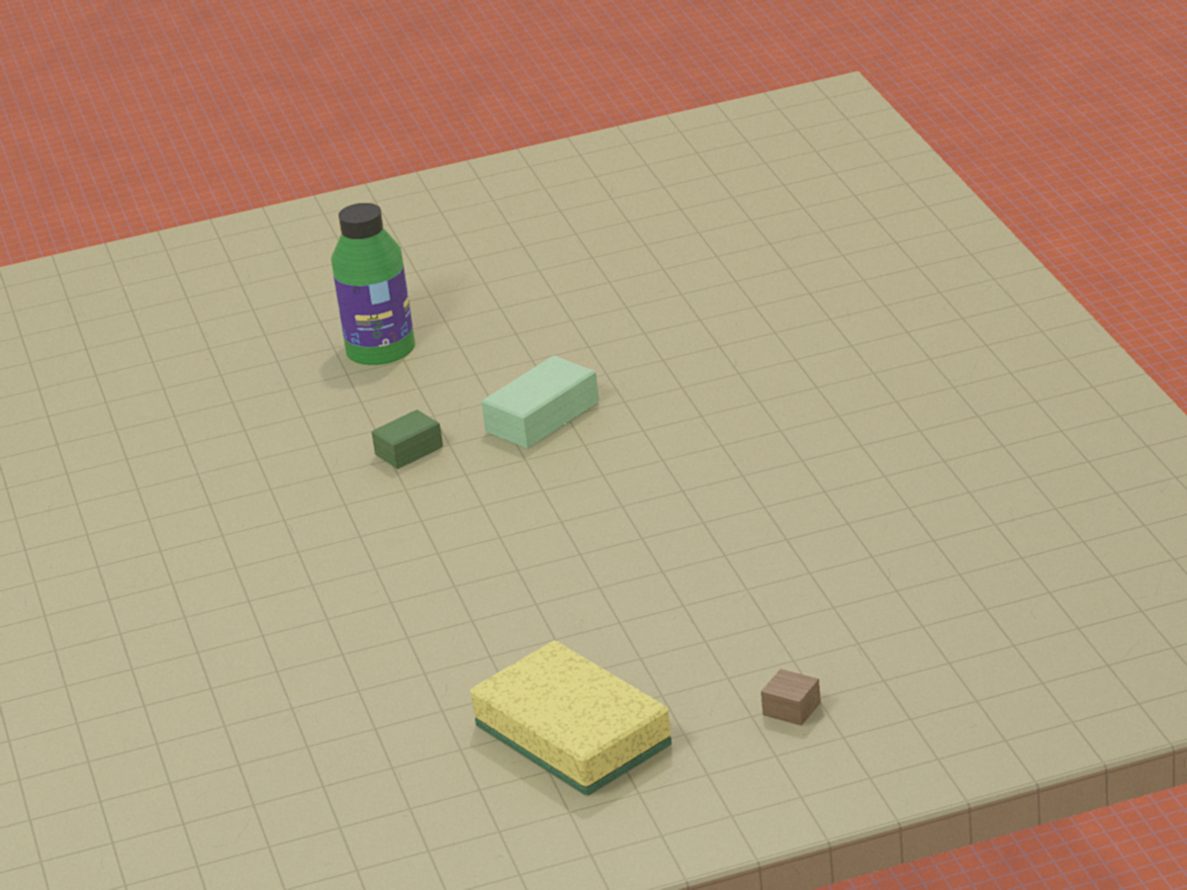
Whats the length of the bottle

around 0.12 m

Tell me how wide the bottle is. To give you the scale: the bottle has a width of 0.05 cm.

It looks closer to 0.05 m, so I'd double-check that 0.05 cm.

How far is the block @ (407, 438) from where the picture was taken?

around 2.15 m

